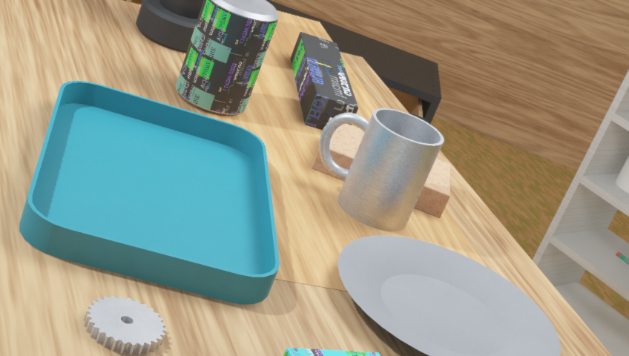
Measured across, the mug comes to 4in.
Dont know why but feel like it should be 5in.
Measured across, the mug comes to 4in.
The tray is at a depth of 36in.
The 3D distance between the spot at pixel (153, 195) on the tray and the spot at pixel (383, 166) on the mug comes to 8in.
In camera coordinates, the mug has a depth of 39in.
